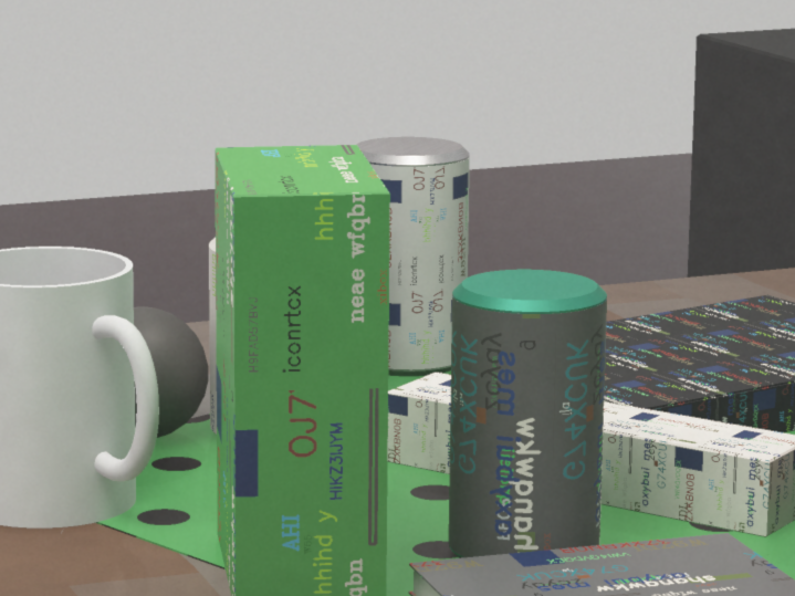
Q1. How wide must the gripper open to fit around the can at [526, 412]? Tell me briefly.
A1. Looks like 65 mm.

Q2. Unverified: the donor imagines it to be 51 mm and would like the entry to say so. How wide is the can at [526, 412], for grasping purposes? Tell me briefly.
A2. roughly 65 mm

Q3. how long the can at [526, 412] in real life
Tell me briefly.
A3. Roughly 122 mm at its longest.

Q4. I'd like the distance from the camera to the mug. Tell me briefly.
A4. About 1251 mm.

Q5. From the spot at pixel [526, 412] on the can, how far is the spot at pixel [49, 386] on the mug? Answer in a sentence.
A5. The distance is about 219 mm.

